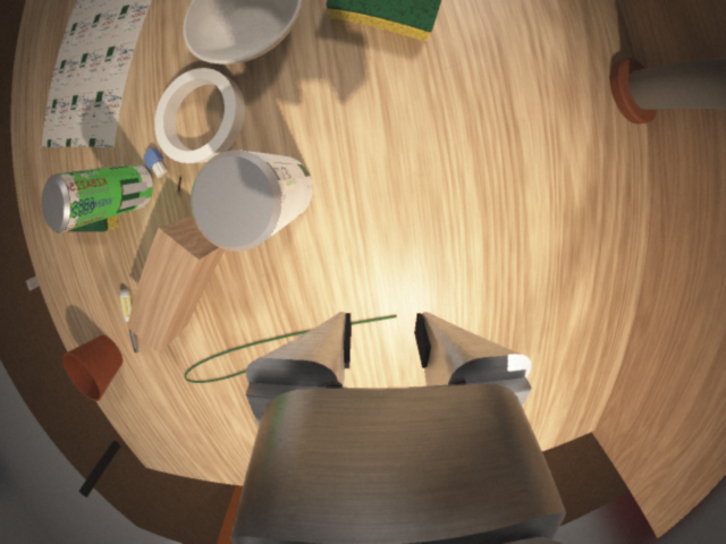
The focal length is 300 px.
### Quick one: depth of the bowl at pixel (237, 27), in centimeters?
22 centimetres.

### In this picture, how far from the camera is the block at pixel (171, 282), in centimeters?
24.5 centimetres.

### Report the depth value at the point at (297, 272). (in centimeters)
31.5 centimetres.

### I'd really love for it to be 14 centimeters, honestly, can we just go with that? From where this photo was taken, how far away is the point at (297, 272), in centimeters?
31.5 centimetres.

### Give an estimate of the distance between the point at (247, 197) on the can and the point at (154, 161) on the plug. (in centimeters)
19.8 centimetres.

